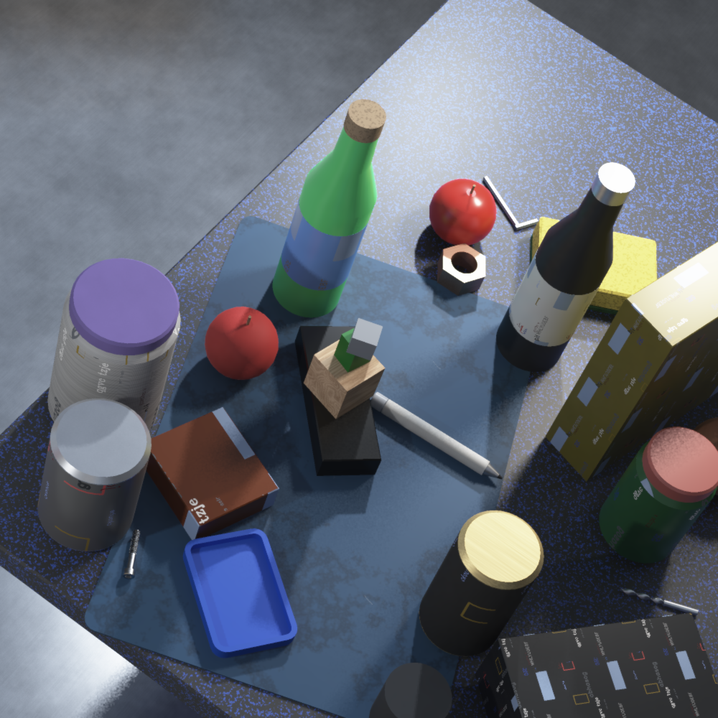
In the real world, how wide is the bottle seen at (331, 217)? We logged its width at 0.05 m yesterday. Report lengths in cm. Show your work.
Physical size ~ 5.0 cm (from the question)
There's nothing to calculate: the width is 5.0 cm.
